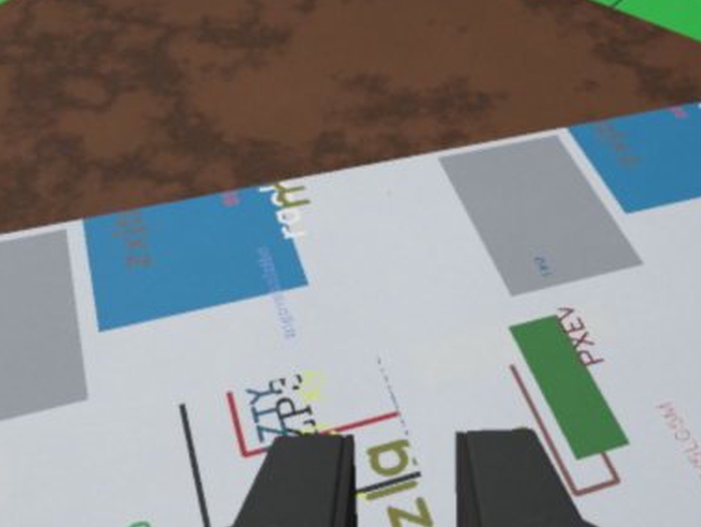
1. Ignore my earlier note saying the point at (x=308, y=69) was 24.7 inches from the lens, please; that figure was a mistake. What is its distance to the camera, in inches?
11 inches.
